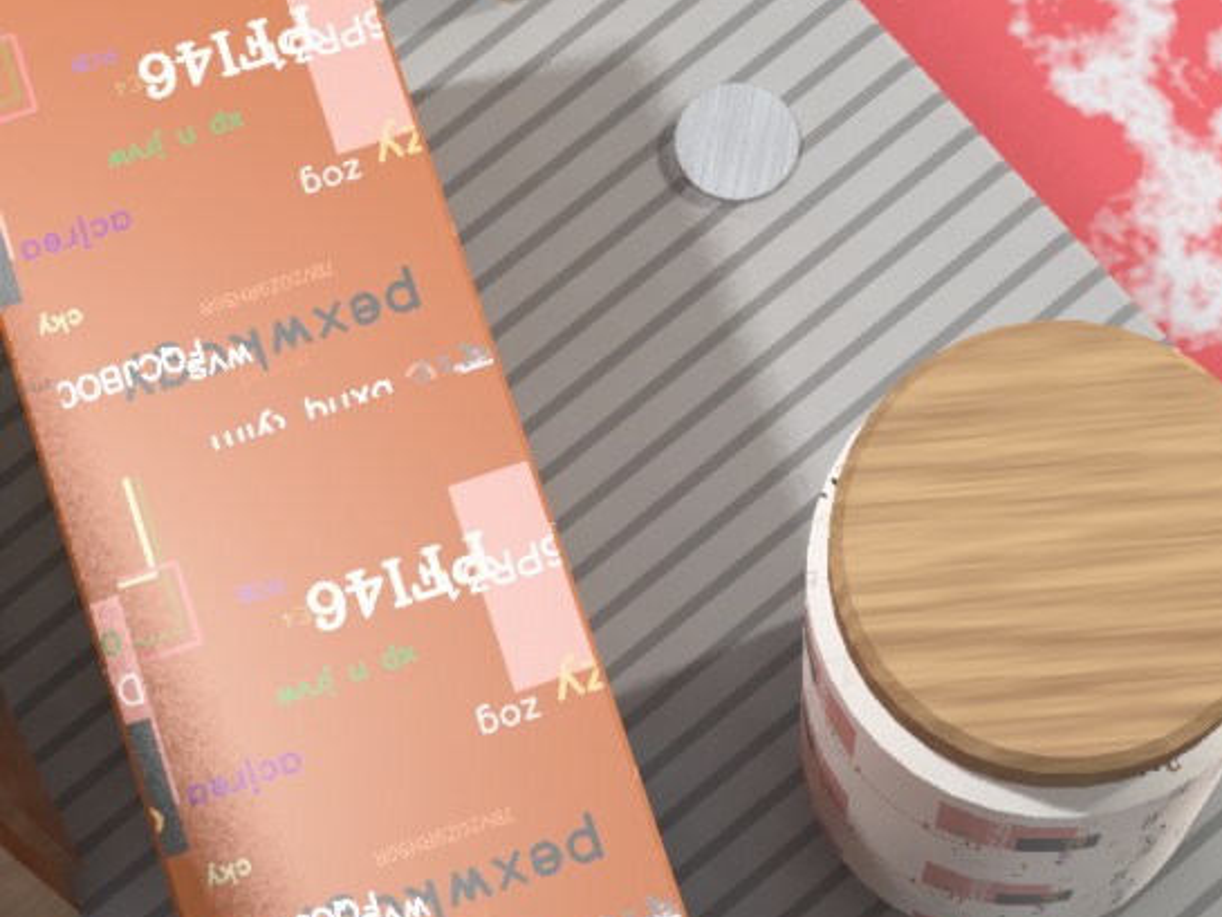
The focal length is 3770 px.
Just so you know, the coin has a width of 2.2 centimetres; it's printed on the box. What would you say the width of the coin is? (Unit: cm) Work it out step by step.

Real span ≈ 2.2 cm (your figure)
There's nothing to calculate: the width is 2.2 cm.
